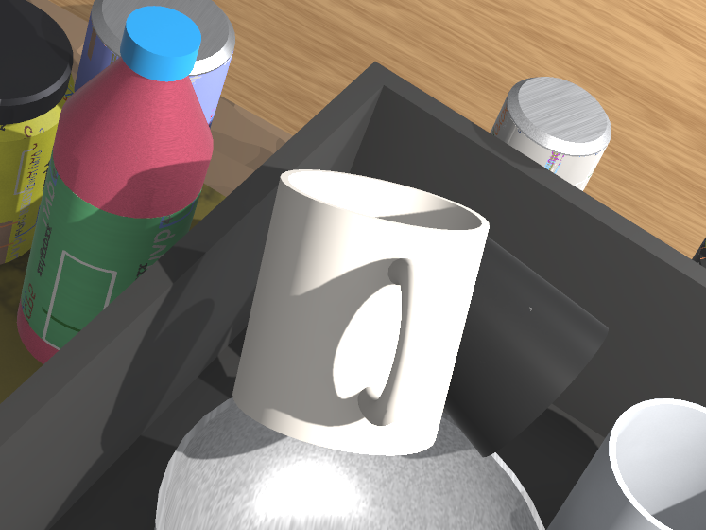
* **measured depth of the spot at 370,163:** 32.4 inches.
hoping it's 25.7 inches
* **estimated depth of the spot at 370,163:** 32.4 inches.
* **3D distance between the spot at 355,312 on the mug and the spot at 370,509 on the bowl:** 6.6 inches.
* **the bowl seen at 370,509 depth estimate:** 29.9 inches.
